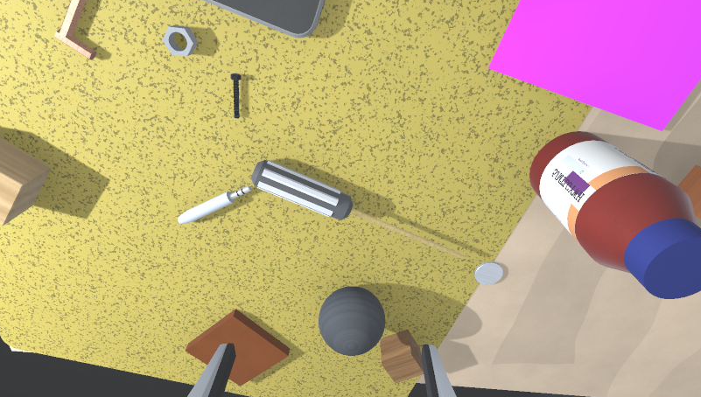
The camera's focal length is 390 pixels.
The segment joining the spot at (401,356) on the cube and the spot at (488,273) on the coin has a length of 85 millimeters.
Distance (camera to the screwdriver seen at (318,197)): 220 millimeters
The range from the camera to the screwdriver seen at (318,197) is 220 millimeters.
